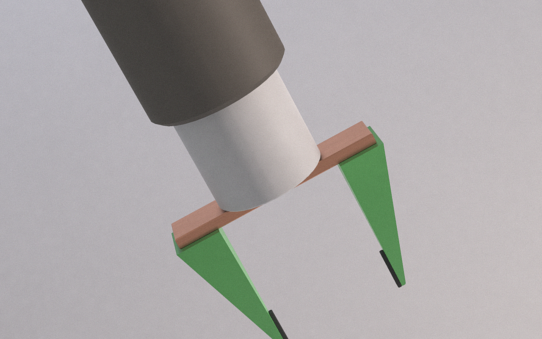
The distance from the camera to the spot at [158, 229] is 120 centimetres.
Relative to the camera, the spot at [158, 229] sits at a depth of 120 centimetres.
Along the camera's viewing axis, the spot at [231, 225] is 120.3 centimetres out.
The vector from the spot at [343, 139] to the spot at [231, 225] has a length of 50.7 centimetres.
